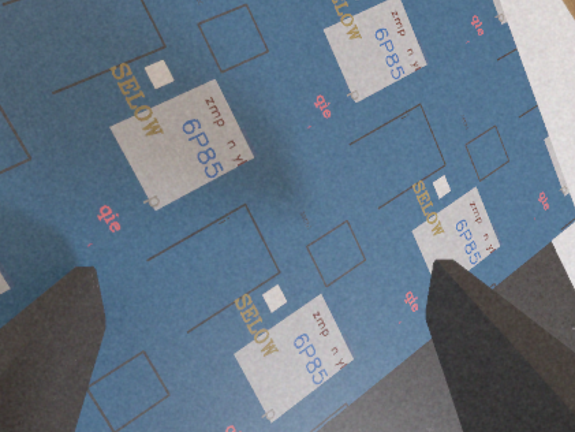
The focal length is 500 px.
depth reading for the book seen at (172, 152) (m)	0.12
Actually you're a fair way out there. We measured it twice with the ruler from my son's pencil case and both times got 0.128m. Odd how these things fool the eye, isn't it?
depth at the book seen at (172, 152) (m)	0.128
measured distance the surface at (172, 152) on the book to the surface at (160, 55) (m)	0.025
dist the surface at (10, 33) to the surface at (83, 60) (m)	0.016
